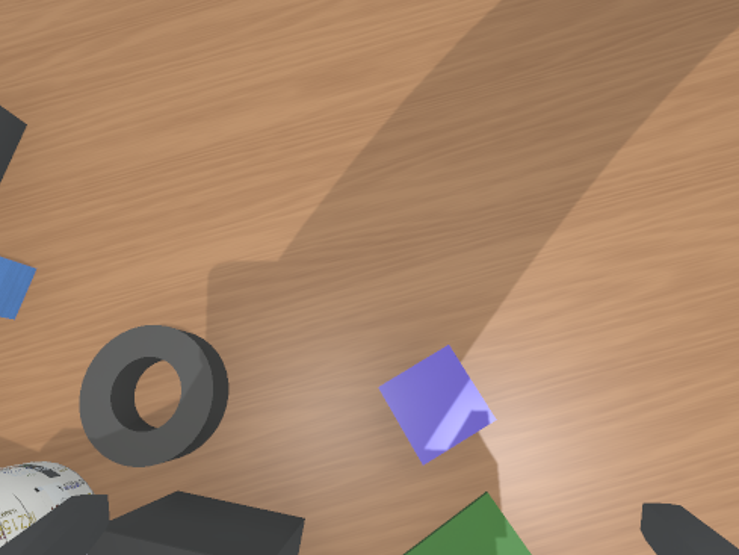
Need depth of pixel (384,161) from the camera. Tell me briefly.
Its depth is about 9.6in.
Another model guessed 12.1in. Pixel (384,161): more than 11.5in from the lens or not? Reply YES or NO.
NO
